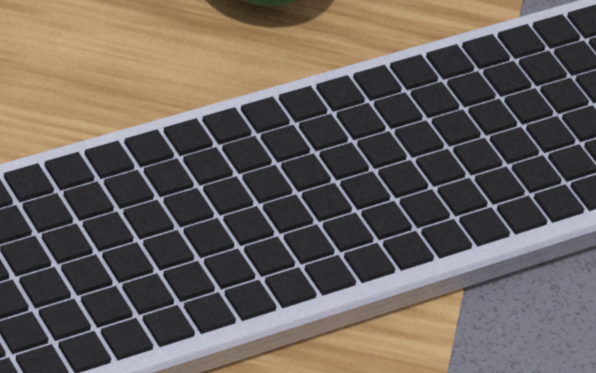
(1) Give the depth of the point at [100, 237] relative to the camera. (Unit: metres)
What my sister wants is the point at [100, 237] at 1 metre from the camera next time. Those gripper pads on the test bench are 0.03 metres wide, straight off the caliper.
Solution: 1.31 metres.
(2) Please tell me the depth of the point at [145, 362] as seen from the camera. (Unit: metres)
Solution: 1.27 metres.
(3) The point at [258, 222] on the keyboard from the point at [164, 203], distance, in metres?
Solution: 0.04 metres.
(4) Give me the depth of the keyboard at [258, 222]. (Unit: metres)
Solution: 1.33 metres.
